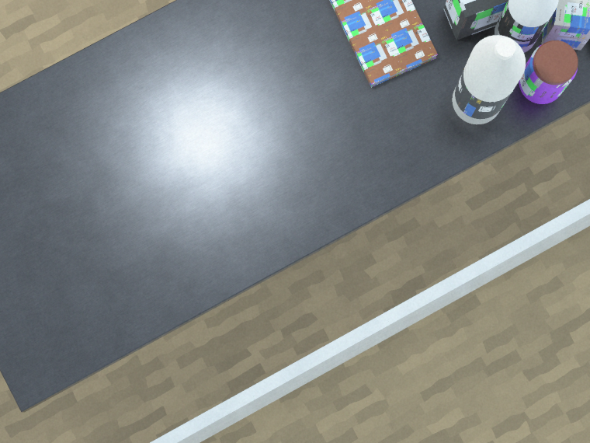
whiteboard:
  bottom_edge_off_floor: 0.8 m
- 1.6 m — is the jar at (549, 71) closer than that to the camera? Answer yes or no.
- no
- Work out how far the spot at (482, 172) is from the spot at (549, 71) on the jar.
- around 0.9 m
